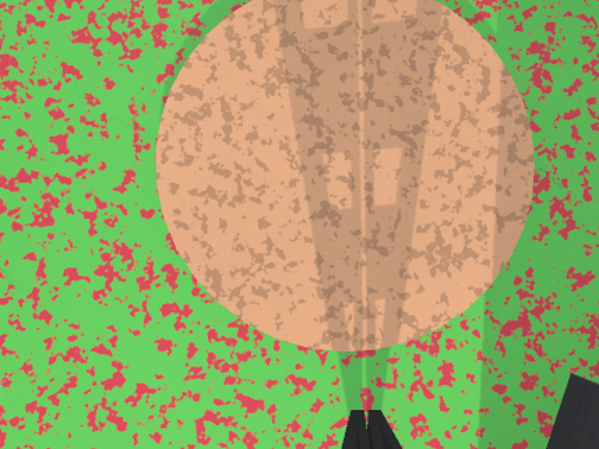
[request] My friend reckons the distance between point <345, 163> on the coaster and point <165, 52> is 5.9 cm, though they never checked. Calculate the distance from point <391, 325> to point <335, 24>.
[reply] 7.1 cm.
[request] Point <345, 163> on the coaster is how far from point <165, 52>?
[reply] 5.1 cm.
